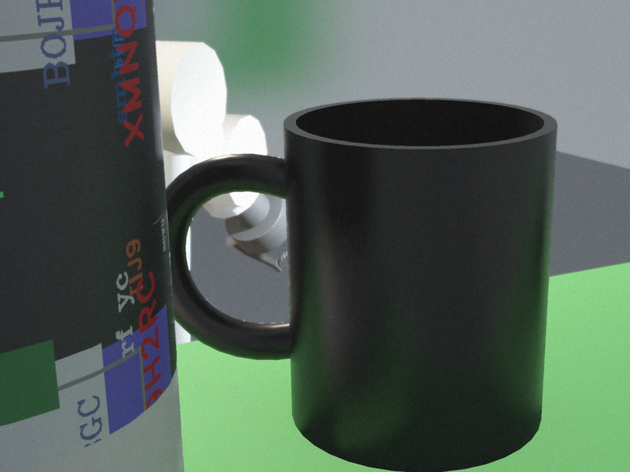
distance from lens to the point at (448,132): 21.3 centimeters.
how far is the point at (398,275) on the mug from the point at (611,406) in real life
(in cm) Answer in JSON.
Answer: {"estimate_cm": 6.6}
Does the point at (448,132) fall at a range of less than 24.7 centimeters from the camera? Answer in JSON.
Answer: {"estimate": true}
